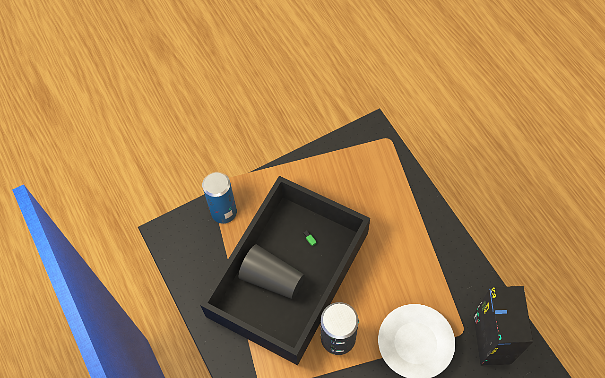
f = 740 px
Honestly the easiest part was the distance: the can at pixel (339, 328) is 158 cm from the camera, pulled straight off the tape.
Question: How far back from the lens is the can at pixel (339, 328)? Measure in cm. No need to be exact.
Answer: 158 cm.

